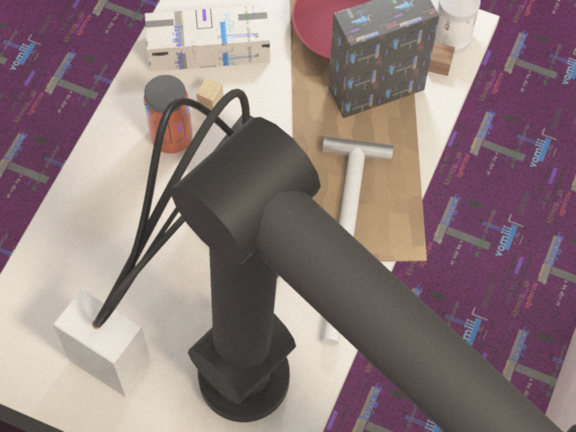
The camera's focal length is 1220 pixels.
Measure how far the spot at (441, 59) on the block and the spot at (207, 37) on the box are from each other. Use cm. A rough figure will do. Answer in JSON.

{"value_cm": 38}

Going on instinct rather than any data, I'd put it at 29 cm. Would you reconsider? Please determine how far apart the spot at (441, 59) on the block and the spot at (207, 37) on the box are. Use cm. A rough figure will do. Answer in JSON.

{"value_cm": 38}

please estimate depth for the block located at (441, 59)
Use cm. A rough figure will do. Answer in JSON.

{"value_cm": 199}

